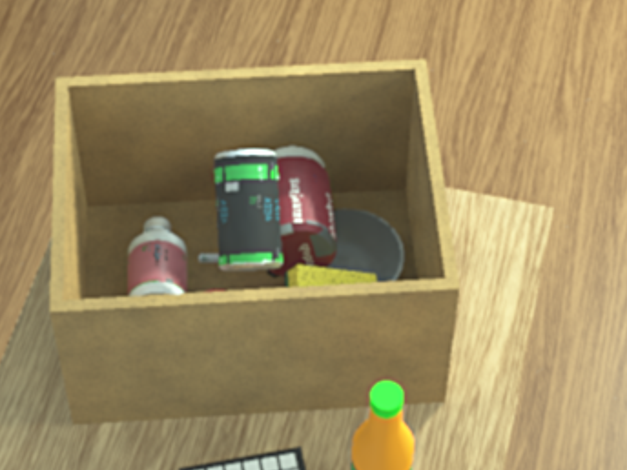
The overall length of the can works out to 0.12 m.
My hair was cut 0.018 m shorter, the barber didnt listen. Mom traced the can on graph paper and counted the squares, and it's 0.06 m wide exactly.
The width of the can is 0.06 m.
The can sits 1.72 m from the camera.
